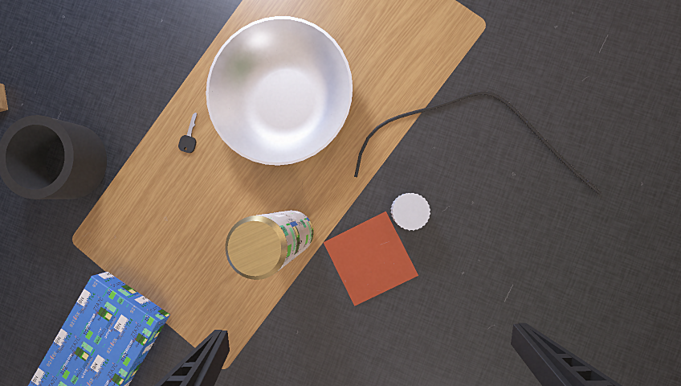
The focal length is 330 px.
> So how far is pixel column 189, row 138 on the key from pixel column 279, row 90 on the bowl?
12.9cm
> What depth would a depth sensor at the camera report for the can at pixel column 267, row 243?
26.6cm
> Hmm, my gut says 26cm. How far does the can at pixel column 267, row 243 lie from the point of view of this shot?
26.6cm
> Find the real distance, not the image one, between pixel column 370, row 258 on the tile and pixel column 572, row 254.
22.9cm
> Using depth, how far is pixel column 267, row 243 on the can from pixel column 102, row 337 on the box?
29.2cm
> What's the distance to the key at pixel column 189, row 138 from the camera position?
41.1cm
